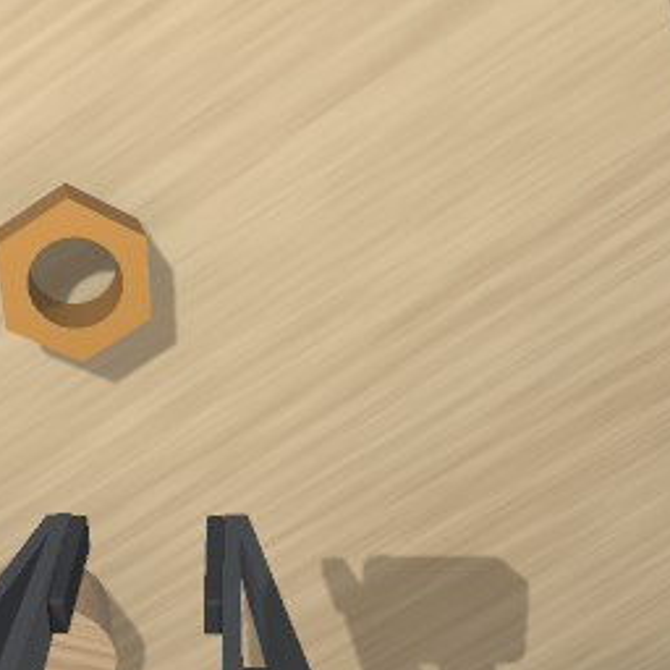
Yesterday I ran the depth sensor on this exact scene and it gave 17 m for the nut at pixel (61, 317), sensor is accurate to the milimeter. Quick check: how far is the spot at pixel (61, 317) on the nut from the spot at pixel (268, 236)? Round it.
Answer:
around 5 cm
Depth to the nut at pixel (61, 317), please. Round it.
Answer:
17 m can't be right. It looks like about 17 cm.
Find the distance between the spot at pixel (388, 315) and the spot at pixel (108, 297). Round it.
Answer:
around 8 cm
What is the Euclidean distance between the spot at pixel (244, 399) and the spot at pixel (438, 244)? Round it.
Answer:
around 6 cm
